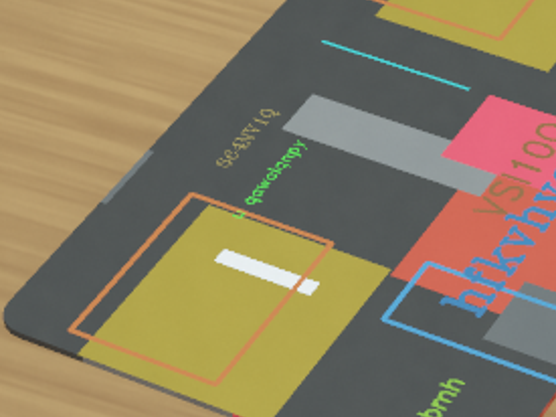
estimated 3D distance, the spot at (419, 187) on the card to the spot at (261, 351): 29 millimetres.
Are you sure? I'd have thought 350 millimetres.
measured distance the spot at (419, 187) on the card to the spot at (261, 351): 29 millimetres.
